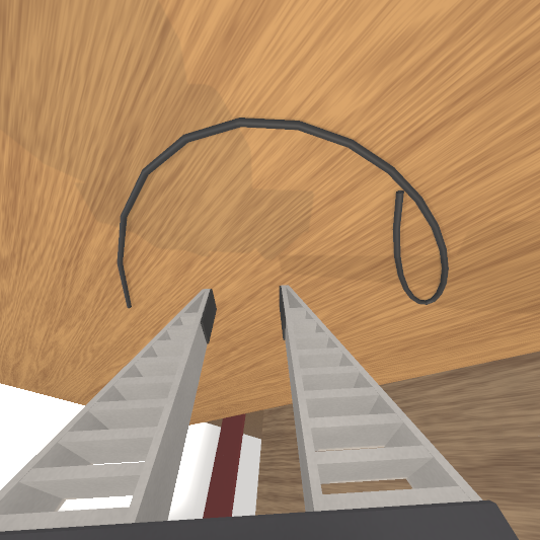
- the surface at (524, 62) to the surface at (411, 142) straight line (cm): 3.4
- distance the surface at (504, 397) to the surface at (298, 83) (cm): 58
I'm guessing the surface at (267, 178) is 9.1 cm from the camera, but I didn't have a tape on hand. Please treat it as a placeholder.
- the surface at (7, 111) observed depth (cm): 8.7
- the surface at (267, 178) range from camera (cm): 9.9
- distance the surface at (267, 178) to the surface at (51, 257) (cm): 16.5
